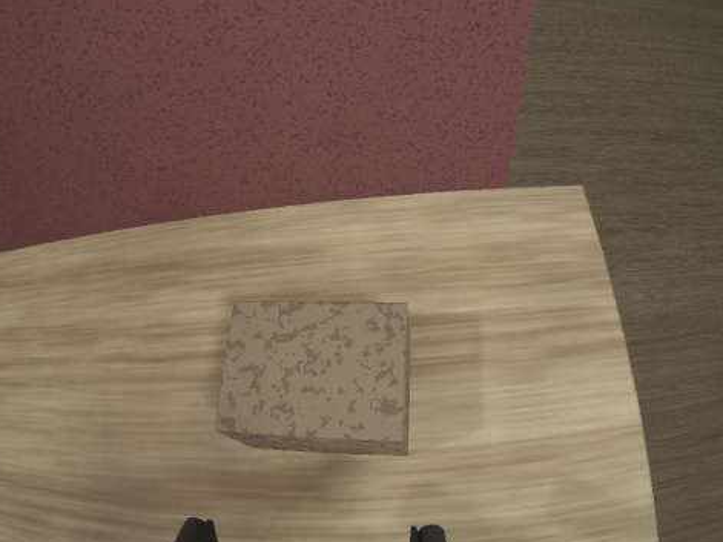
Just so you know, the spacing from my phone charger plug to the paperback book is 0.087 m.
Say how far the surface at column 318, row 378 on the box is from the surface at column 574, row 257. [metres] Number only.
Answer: 0.159
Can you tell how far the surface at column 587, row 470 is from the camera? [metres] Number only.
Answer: 0.2
